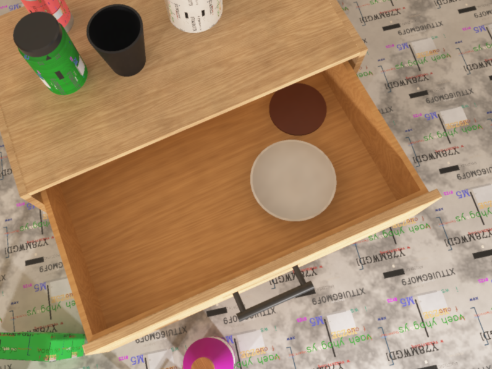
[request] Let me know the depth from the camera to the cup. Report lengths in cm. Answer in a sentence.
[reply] I'd say 69.4 cm.
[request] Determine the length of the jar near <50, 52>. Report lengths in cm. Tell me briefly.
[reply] About 12 cm, I think.
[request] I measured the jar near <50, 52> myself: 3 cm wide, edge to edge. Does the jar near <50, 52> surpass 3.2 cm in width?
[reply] no
